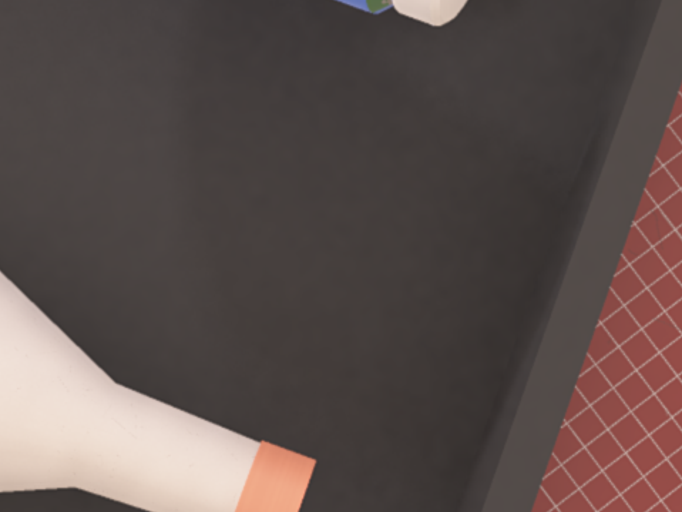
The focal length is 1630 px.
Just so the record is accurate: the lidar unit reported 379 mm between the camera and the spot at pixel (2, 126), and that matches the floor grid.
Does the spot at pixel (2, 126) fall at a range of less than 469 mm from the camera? Yes
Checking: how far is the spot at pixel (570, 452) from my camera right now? 378 mm
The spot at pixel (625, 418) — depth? 378 mm
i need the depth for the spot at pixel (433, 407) 377 mm
